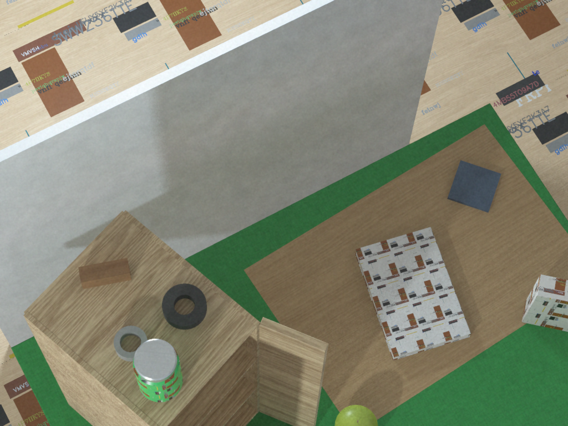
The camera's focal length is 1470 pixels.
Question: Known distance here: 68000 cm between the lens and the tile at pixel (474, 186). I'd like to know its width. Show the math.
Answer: 68000 cm can't be right, so I'll go by the picture.
Depth ≈ 293.9 cm
Opposite edges: (453, 179), (494, 193)
Span in pixels = √((494 - 453)² + (193 - 179)²) = 43 px
True span = depth · span in pixels / focal length = 293.9 · 43 / 1470 = 8.6 cm
